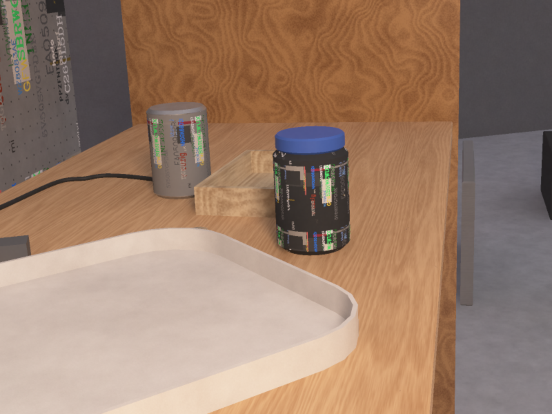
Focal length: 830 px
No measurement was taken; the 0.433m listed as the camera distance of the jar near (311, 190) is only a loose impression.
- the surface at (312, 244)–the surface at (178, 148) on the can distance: 0.281m.
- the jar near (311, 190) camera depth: 0.775m.
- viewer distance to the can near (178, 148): 1.001m.
